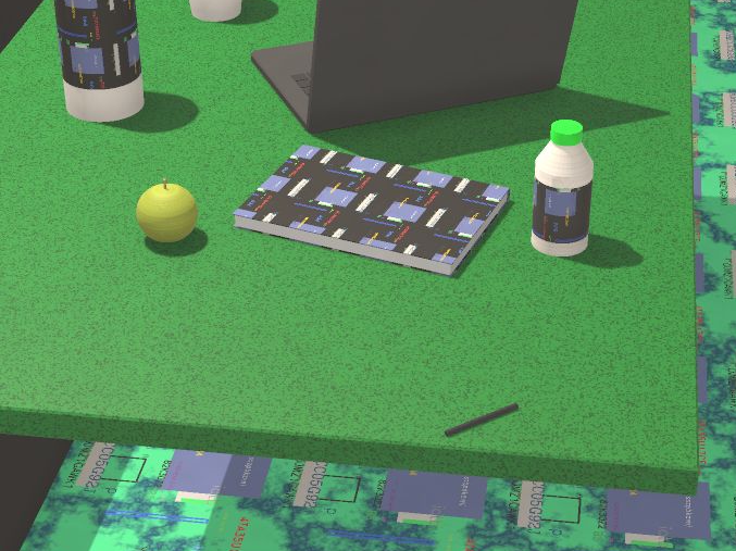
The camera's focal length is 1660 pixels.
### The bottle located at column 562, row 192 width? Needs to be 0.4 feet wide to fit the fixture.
0.2 feet

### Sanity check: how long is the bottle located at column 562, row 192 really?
0.4 feet

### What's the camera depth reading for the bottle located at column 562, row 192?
5.2 feet

